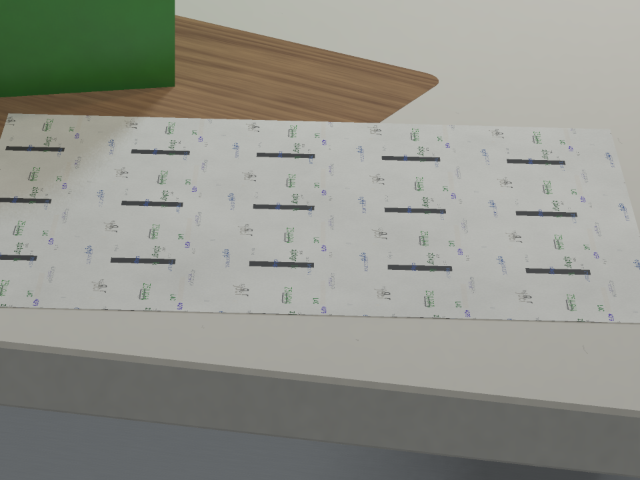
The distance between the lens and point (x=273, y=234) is 105 cm.
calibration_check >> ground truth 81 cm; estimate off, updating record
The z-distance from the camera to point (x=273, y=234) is 81 cm.
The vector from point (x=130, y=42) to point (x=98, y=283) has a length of 17 cm.
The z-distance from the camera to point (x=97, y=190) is 84 cm.
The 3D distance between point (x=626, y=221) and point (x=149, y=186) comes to 17 cm.
